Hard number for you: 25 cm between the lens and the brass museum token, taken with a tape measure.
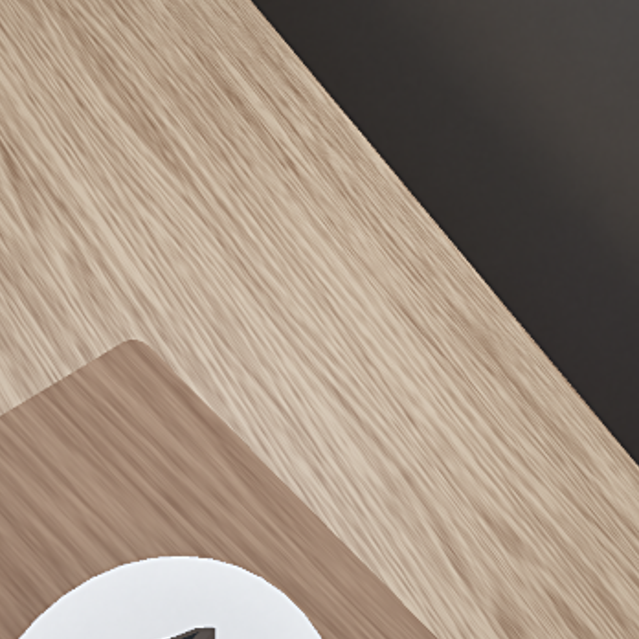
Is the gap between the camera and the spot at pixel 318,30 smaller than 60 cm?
No.
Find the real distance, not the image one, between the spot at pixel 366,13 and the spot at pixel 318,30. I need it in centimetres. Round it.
About 8 cm.
